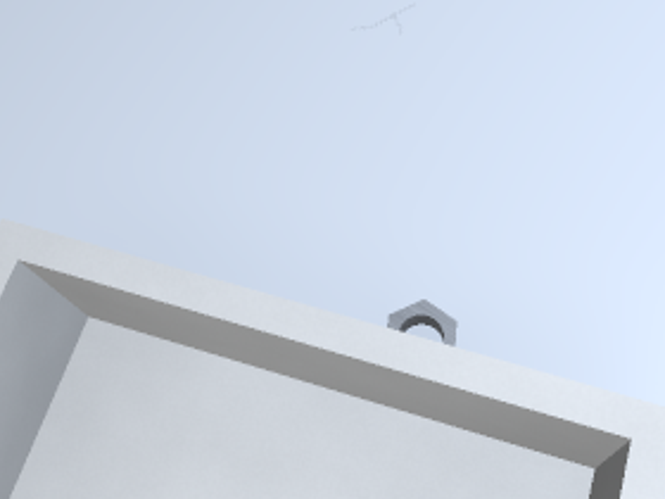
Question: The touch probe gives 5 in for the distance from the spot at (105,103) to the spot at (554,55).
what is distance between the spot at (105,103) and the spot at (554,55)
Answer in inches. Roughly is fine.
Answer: 5 in

